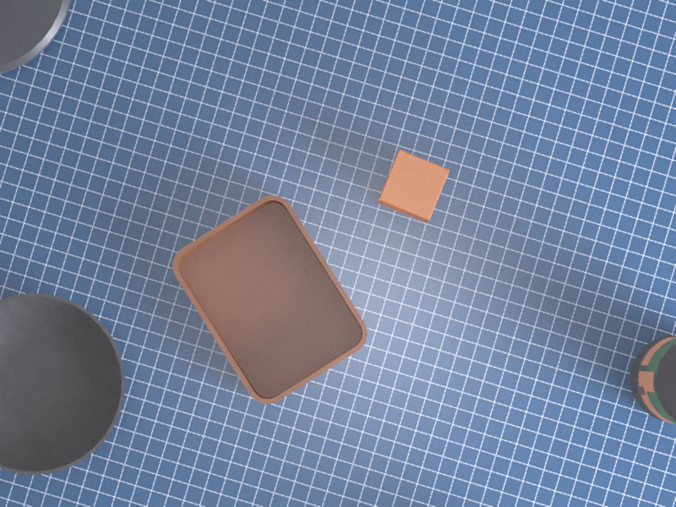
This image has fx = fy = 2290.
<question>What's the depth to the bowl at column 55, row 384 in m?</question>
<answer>Close to 1.99 m.</answer>
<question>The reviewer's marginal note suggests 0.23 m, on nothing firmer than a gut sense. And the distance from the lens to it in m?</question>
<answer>The bowl at column 55, row 384 sits about 1.99 m away.</answer>
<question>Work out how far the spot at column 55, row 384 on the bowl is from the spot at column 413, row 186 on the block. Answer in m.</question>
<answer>Roughly 0.36 m.</answer>
